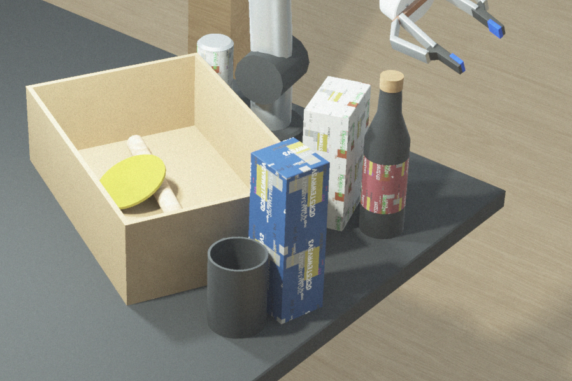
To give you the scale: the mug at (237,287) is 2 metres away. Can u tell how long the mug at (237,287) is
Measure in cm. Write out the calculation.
Distance from the camera ≈ 200.0 cm (your figure)
Edge pixels: (236, 338), (238, 236)
Span in the image = √((238 − 236)² + (338 − 236)²) = 102 px
Focal length ≈ 1620 px
Actual span = distance from the camera × span in the image ÷ focal length = 200.0 × 102 ÷ 1620 = 12.6 cm
